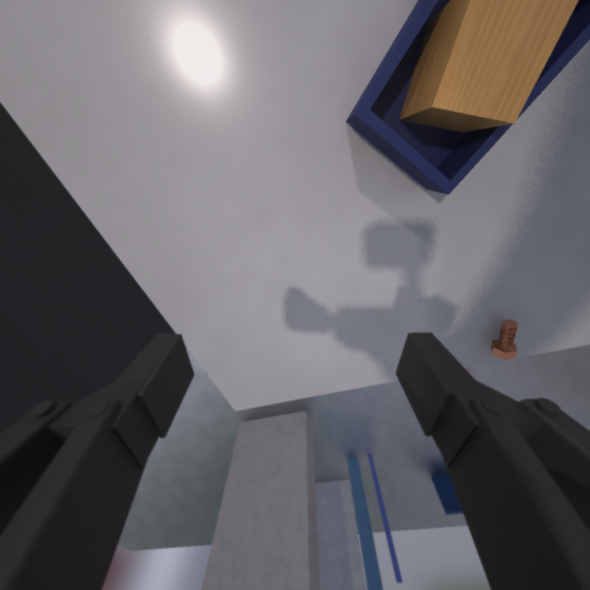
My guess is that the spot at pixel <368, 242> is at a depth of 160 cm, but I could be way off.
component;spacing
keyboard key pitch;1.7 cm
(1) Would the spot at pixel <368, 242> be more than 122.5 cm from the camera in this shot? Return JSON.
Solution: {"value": false}
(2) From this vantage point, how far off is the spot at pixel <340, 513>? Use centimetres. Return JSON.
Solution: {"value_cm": 212.6}
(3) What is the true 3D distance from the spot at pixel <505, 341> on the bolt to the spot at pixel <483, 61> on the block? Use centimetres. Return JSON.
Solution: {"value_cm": 24.1}
